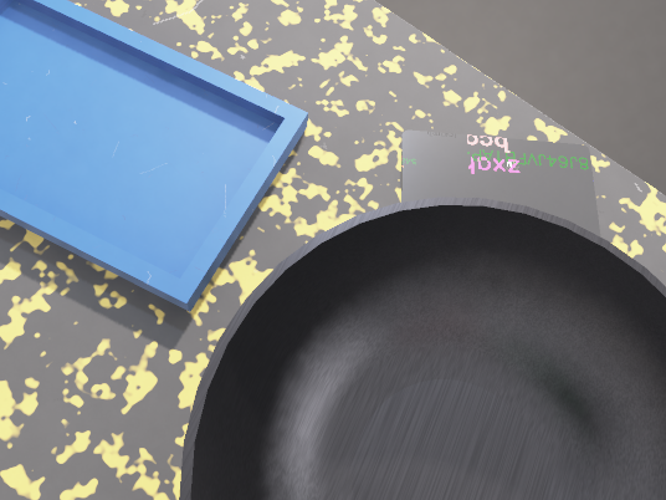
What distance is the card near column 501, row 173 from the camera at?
The card near column 501, row 173 sits about 28.7 cm away.
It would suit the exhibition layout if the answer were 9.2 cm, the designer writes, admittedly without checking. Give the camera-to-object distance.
That's 28.7 cm.
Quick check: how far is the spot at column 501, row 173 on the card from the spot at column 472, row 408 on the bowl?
It's about 10.4 cm.
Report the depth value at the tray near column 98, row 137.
The depth is 27.9 cm.
